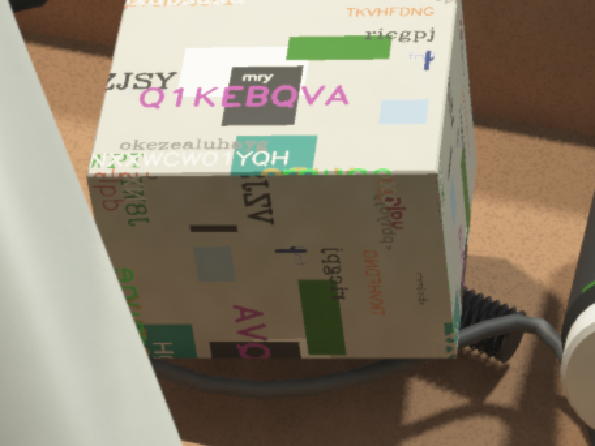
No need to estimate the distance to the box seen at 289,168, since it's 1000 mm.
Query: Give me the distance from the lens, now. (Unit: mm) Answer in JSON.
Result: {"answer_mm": 1000}
